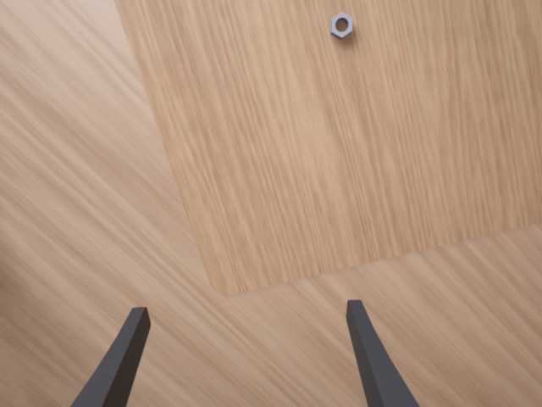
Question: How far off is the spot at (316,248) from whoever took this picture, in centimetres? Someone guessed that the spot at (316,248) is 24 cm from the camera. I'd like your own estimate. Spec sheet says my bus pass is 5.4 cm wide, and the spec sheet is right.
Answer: 32.4

